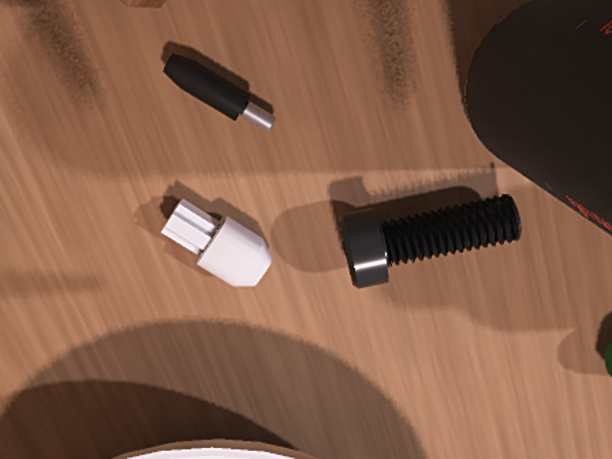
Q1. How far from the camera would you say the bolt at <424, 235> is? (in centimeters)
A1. Around 19.9 cm.

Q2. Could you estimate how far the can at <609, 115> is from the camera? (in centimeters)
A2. Around 11.3 cm.

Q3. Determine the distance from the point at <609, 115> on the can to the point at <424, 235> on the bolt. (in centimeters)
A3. Around 9 cm.

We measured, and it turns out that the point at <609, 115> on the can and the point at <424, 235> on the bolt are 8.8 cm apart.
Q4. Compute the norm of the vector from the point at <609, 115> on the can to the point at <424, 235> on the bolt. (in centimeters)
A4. 8.8 cm.

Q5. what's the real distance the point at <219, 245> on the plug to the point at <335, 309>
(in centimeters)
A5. Around 5 cm.

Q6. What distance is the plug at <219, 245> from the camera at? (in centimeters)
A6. Around 19.8 cm.

